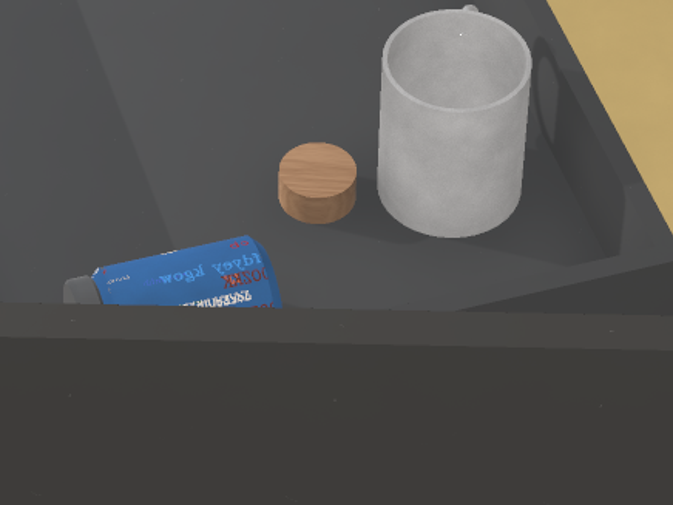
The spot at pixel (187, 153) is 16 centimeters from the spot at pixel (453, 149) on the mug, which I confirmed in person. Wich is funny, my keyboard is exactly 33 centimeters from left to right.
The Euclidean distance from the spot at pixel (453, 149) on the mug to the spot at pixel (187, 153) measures 16 centimeters.
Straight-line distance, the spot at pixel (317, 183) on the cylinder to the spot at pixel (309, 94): 9 centimeters.
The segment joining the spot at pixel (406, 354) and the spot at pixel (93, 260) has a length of 49 centimeters.
